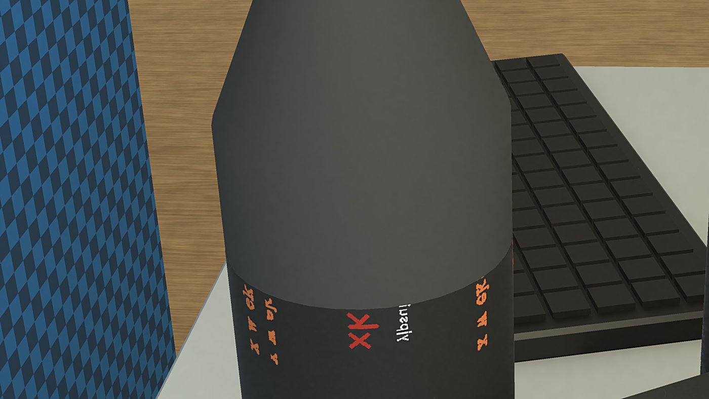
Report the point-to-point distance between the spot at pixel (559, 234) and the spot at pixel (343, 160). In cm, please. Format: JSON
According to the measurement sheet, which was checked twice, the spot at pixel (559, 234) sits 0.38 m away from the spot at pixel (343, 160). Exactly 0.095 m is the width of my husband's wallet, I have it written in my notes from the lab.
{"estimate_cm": 38}
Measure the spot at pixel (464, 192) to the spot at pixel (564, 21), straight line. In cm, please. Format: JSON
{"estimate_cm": 335.8}
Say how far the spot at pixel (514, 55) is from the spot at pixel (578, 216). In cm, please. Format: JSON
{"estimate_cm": 277.2}
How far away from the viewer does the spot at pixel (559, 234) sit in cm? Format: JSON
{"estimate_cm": 74.2}
